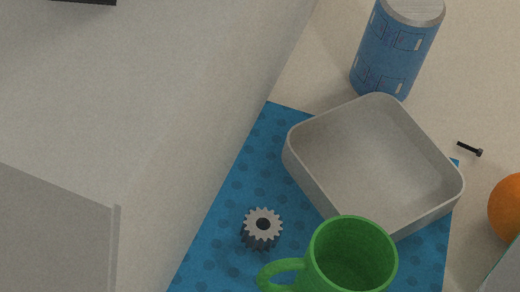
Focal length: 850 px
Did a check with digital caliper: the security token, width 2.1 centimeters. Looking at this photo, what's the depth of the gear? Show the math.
True size ≈ 3.2 cm
Opposite edges: (242, 224), (279, 236)
Size in pixels = √((279 - 242)² + (236 - 224)²) = 39 px
Depth = focal length × true size / size in pixels = 850 × 3.2 / 39 = 69.7 cm
